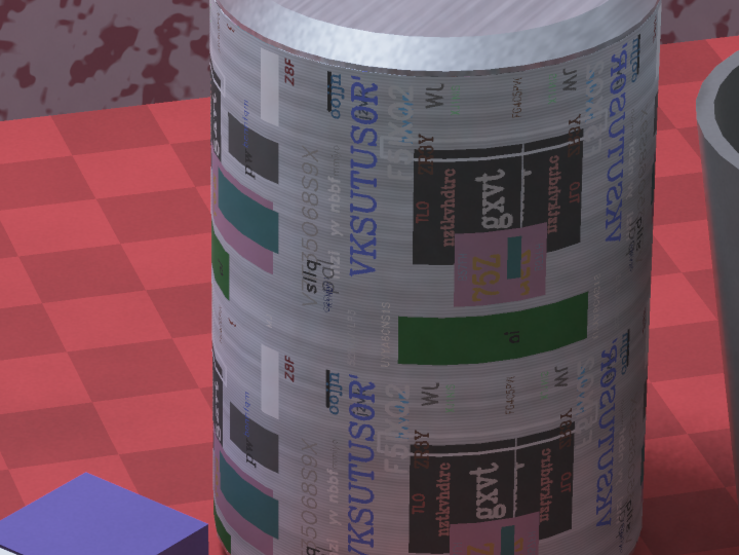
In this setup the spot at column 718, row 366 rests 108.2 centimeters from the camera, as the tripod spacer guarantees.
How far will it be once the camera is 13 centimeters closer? 95.2 centimeters
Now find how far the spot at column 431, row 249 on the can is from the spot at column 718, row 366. 15.7 centimeters
